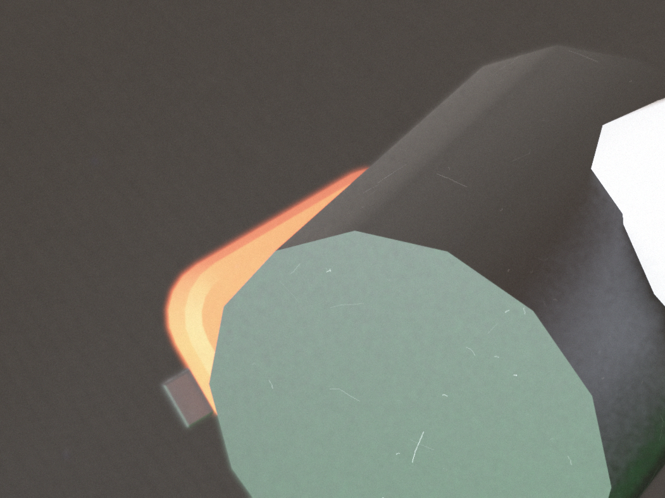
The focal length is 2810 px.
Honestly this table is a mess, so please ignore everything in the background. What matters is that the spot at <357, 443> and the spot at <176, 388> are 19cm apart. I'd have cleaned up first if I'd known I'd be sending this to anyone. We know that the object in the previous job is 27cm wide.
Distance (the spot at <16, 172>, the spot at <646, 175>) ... 273cm
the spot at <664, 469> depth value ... 258cm
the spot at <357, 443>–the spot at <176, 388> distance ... 19cm
